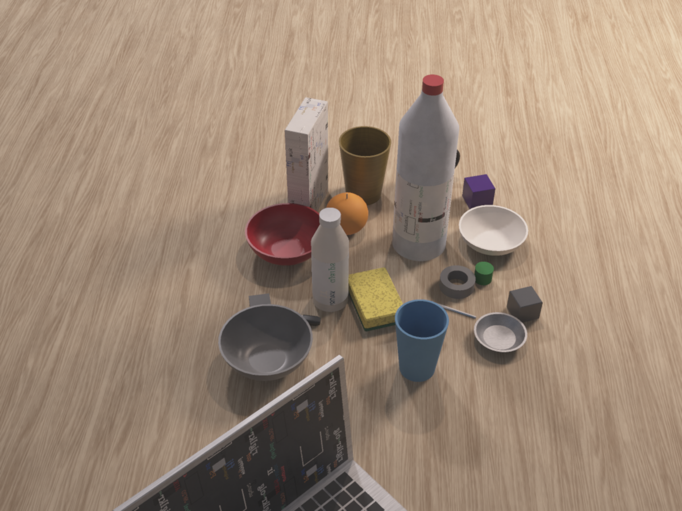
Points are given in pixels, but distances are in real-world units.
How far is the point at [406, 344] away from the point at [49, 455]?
492 millimetres
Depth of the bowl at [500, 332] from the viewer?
1326 millimetres
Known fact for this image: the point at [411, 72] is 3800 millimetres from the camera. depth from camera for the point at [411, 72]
3800 millimetres
